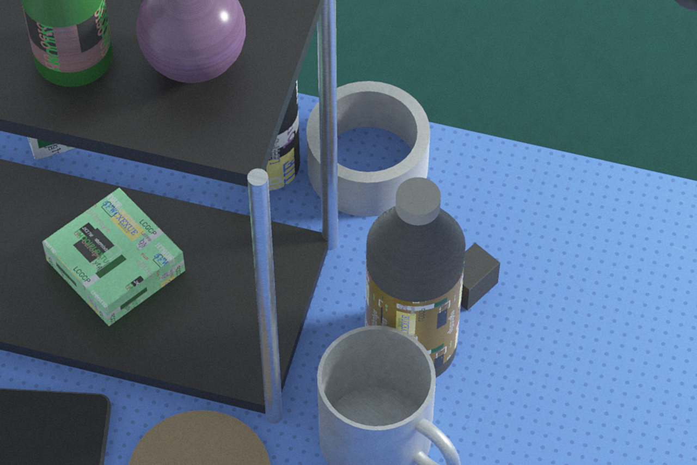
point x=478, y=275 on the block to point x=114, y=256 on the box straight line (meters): 0.27
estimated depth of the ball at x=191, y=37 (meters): 1.22
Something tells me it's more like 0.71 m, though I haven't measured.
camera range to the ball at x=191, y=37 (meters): 1.22
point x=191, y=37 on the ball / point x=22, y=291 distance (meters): 0.39
